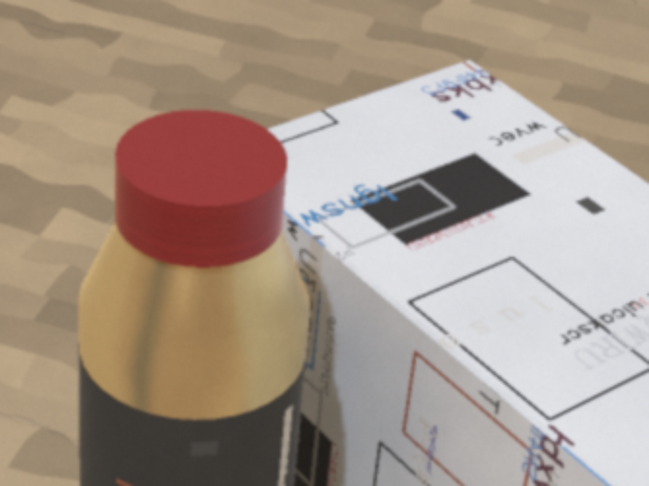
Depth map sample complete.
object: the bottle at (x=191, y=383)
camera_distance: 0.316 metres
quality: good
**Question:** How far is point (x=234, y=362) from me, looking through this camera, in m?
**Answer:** 0.316

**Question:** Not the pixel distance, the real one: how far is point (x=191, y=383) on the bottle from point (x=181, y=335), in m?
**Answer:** 0.009

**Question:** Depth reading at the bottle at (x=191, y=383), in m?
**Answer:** 0.316

